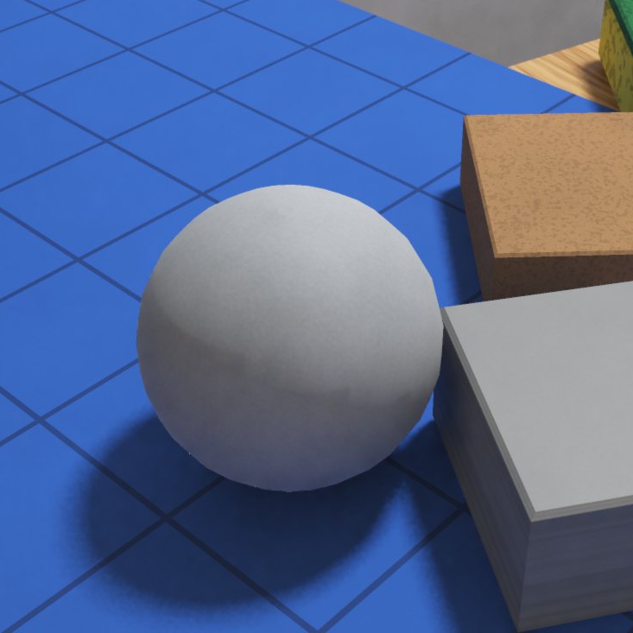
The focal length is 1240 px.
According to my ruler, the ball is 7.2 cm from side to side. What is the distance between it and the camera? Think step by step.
Physical span = 7.2 cm (your figure)
Edges: (175, 236), (403, 439)
Apparent span = √((403 − 175)² + (439 − 236)²) = 305 px
Distance from the camera = focal length × physical span / apparent span = 1240 × 7.2 / 305 = 29.3 cm
